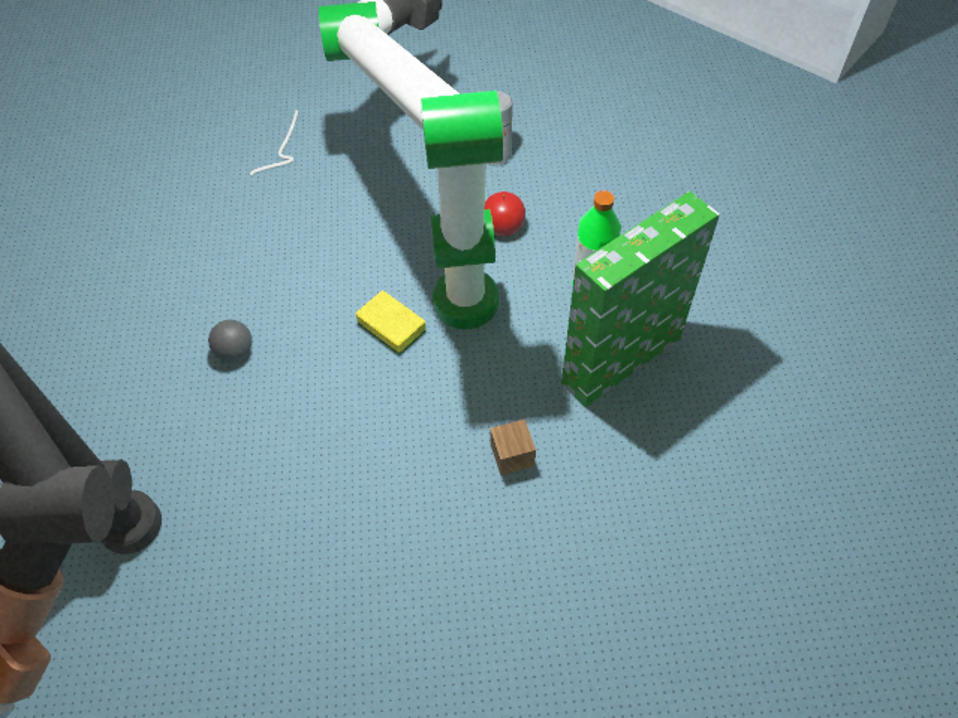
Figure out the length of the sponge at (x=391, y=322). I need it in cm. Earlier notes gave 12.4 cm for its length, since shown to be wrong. Around 10.4 cm
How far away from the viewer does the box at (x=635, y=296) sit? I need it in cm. Around 112.1 cm
